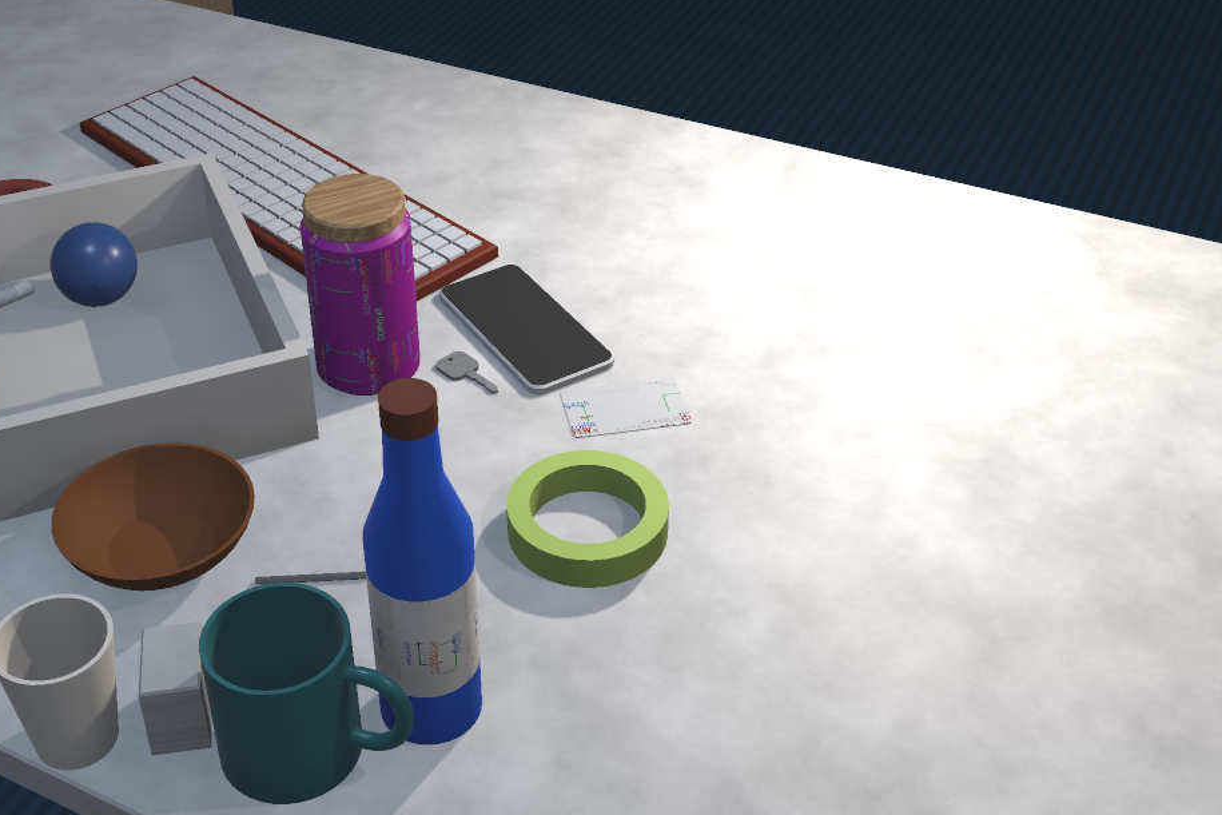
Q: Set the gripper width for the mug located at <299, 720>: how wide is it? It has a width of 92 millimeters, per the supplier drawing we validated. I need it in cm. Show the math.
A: Actual size ≈ 9.2 cm (given)
There's nothing to calculate: the width is 9.2 cm.
